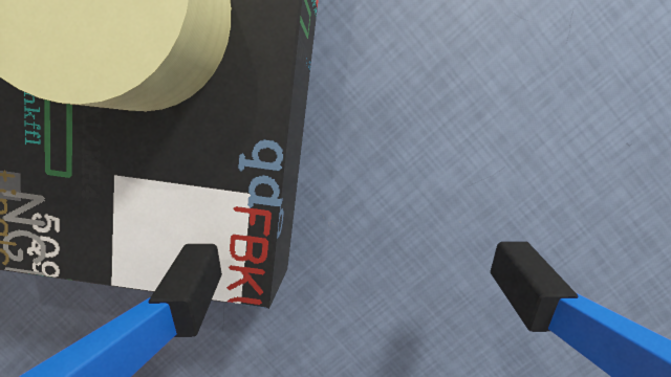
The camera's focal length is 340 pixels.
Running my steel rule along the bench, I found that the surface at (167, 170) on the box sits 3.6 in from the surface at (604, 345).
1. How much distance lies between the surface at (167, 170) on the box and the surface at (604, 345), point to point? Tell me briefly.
That's given as 3.6 in.
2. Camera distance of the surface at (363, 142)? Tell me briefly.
Depth: 4 in.
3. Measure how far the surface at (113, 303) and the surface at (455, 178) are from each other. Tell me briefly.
It comes to 4.6 in.
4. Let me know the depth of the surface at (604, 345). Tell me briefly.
The camera is 2.2 in from the surface at (604, 345).
